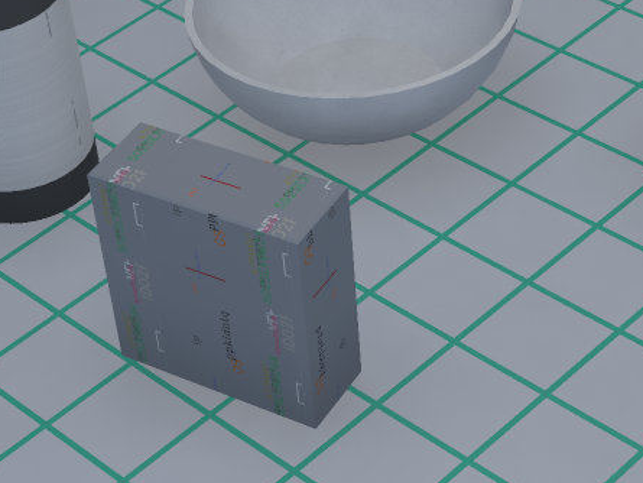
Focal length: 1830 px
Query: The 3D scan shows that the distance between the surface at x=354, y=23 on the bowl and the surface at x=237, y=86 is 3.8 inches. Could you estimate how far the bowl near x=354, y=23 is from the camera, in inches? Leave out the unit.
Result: 28.5
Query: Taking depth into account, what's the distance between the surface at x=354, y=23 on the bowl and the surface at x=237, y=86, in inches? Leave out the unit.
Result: 3.8
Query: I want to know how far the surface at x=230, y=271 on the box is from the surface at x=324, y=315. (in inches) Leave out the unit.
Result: 1.2
